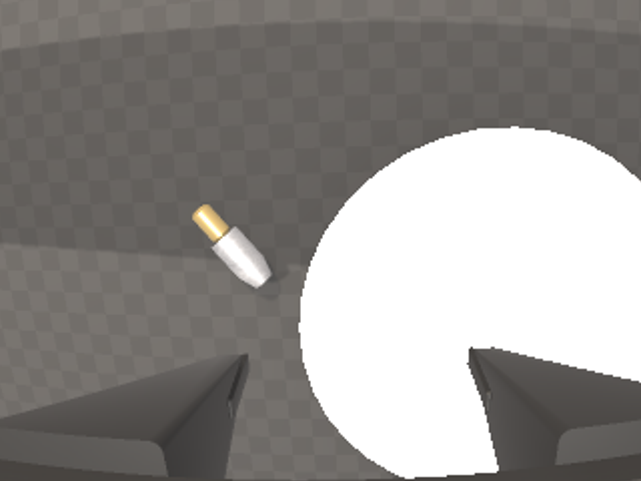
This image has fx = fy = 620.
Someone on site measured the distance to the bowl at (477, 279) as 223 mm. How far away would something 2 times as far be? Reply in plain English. It works out to 446 mm.
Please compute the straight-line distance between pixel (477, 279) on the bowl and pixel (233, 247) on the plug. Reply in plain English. Straight line: 89 mm.
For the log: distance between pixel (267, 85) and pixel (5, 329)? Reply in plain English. 160 mm
